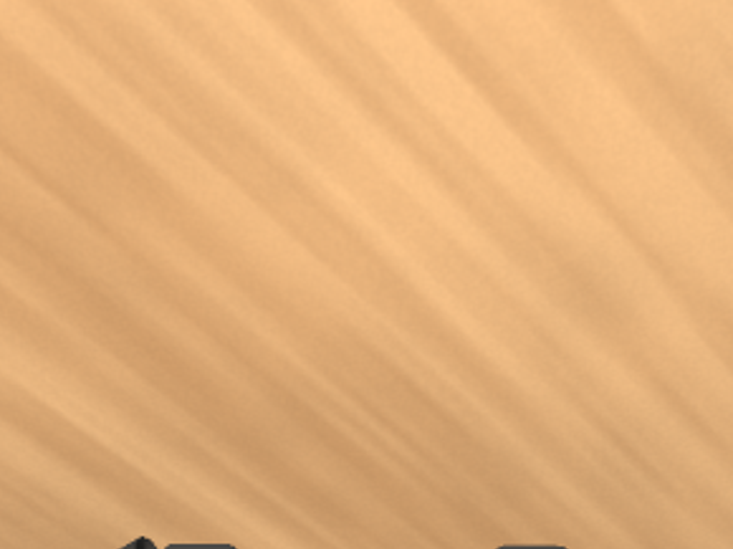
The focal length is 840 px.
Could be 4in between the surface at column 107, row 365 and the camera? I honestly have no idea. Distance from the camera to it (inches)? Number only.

4.8

